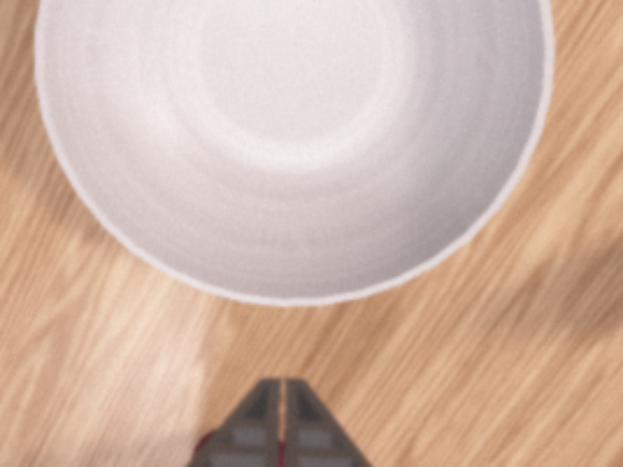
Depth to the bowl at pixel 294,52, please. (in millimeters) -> 259 millimeters
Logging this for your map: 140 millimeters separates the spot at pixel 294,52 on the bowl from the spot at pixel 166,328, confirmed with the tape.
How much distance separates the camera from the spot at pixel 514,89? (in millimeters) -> 236 millimeters
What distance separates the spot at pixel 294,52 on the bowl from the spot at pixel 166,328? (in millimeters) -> 140 millimeters
